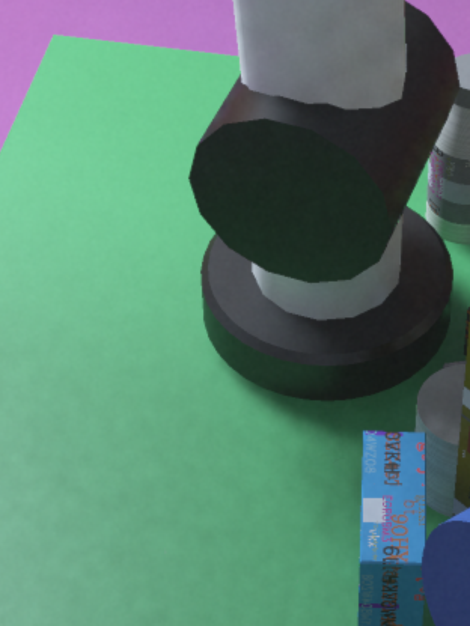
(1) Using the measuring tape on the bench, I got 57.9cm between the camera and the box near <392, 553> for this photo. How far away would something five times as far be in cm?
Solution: 289.5cm
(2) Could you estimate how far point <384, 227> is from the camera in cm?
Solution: 63.4cm
